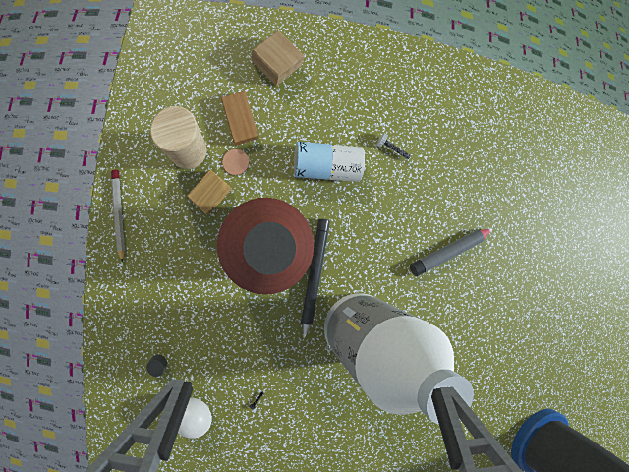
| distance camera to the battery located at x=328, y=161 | 13.9 in |
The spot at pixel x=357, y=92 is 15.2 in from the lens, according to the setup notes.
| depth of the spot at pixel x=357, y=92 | 15.2 in |
